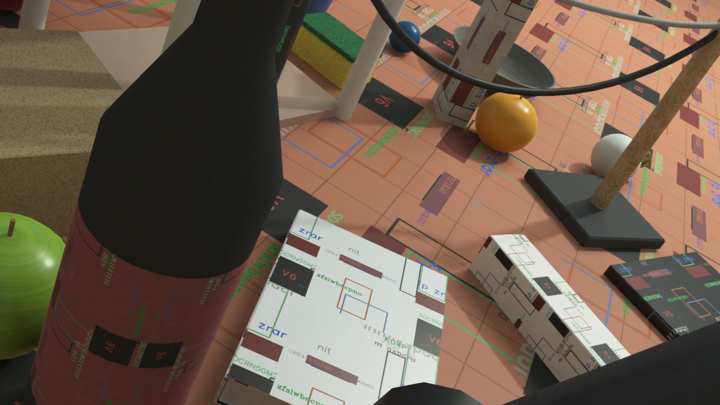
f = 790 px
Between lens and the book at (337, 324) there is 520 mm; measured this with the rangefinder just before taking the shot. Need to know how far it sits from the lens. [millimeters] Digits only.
520

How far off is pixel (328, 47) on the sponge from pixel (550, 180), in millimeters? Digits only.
280

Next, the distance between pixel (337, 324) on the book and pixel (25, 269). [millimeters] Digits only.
204

